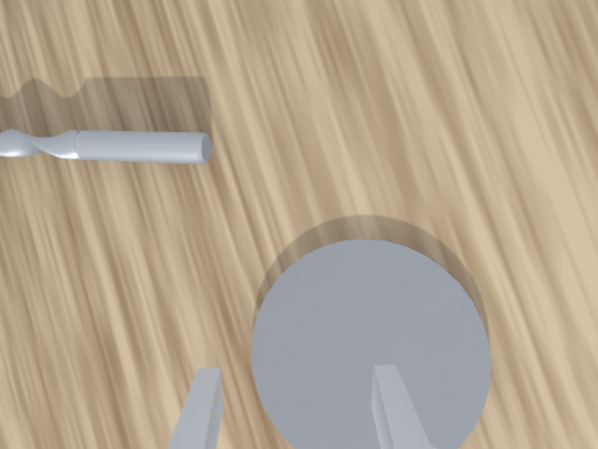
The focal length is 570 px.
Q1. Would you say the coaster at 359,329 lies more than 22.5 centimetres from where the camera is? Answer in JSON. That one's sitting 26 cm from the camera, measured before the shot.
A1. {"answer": true}

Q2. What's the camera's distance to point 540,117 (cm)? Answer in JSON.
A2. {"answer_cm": 24.6}

